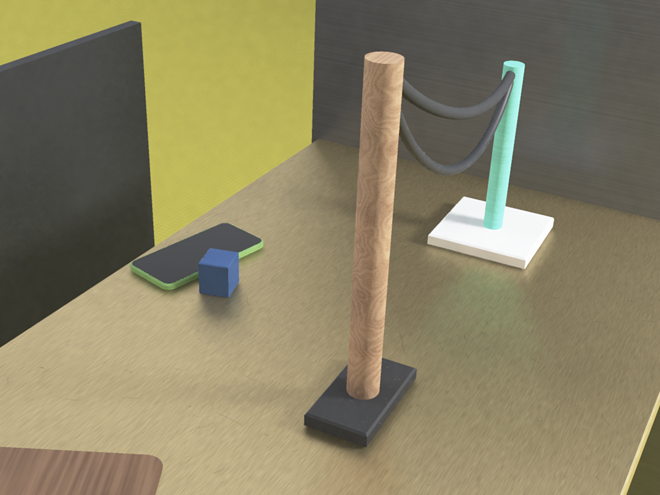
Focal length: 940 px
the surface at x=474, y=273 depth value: 1.066 m
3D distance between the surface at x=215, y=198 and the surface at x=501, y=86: 1.722 m
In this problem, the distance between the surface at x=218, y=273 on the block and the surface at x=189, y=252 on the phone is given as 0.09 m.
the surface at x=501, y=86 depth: 0.977 m
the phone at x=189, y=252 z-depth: 1.026 m
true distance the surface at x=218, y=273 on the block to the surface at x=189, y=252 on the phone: 0.09 m
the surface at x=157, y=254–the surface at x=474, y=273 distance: 0.345 m
